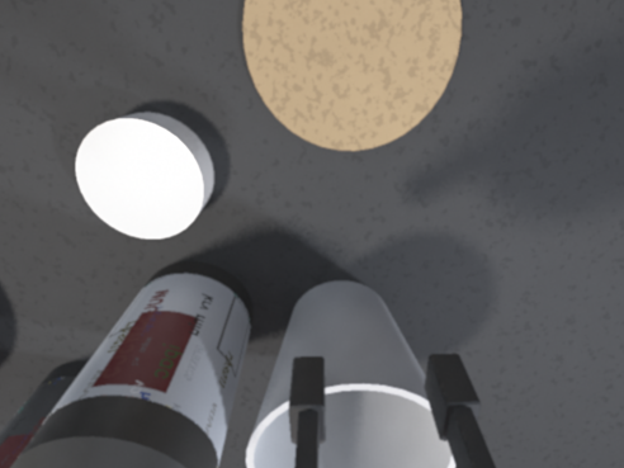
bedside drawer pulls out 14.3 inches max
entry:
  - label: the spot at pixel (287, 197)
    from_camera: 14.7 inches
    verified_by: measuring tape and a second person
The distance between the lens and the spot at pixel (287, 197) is 14.7 inches.
